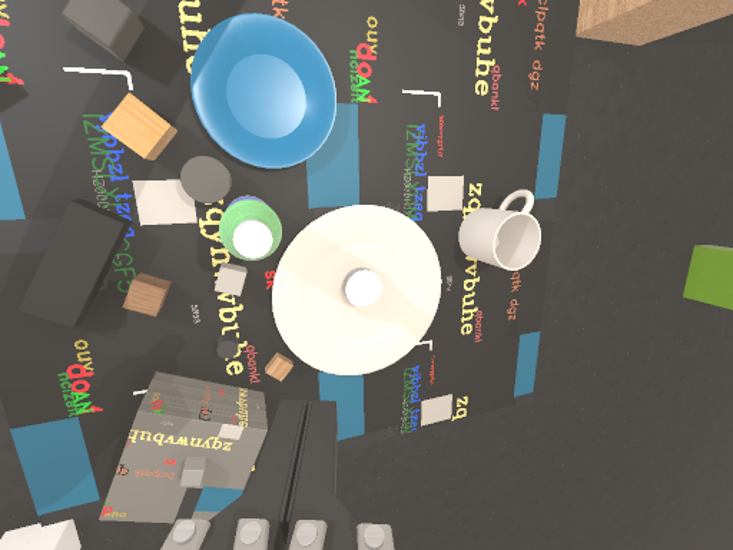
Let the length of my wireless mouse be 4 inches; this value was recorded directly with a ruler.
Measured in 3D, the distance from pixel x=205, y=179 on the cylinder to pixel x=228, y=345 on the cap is 8 inches.
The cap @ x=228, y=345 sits 18 inches from the camera.
